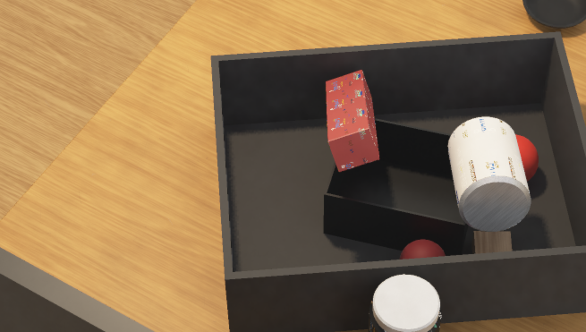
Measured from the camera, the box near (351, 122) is 5 ft away.
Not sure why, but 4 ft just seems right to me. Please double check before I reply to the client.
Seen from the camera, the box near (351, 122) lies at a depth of 5 ft.
